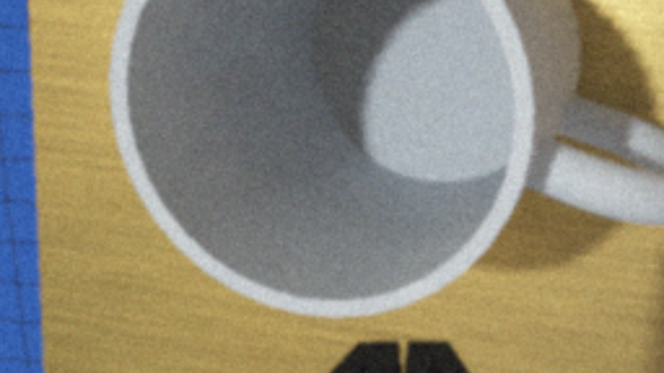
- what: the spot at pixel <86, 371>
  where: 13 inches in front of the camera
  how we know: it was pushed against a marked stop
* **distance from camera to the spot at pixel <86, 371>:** 13 inches
